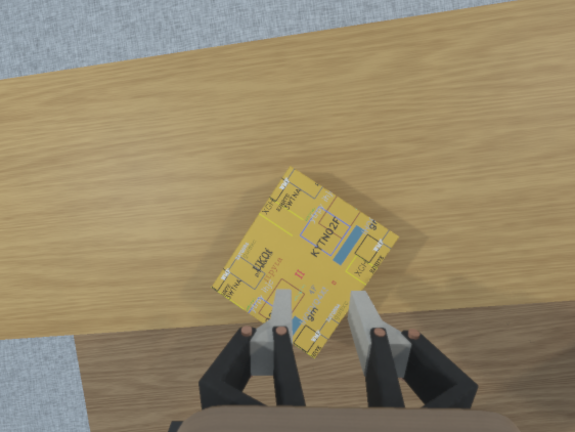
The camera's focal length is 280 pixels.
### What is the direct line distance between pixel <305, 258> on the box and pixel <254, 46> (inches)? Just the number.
7.9

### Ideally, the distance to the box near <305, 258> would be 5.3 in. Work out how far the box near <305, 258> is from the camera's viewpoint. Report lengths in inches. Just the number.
8.8

